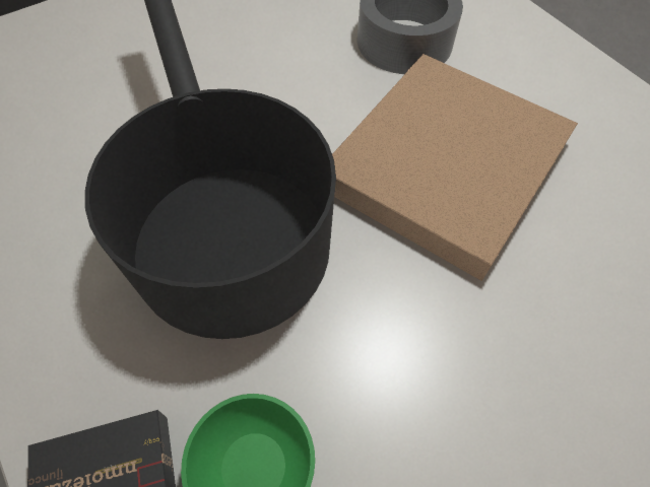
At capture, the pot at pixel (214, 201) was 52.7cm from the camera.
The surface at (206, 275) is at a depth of 48.3cm.
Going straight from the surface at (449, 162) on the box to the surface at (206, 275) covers 26.5cm.
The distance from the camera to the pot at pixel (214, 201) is 52.7cm.
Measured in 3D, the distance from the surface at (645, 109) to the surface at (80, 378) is 67.1cm.
